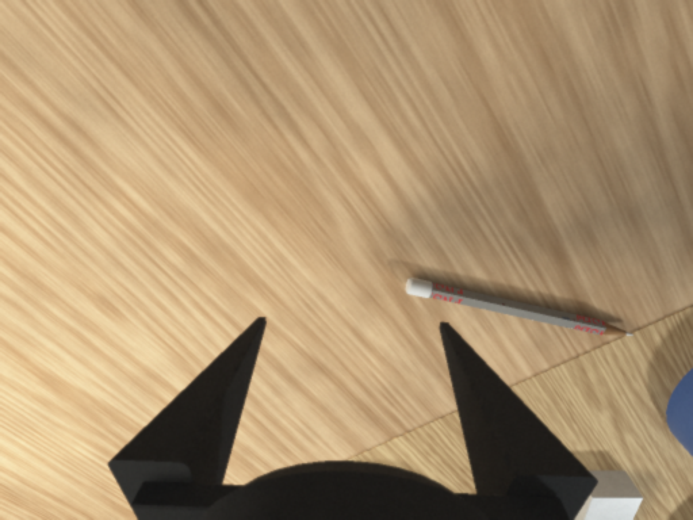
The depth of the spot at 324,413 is 0.25 m.
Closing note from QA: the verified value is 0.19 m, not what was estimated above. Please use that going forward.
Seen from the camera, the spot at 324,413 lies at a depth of 0.19 m.
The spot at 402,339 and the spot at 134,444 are 0.12 m apart.
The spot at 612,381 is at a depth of 0.17 m.
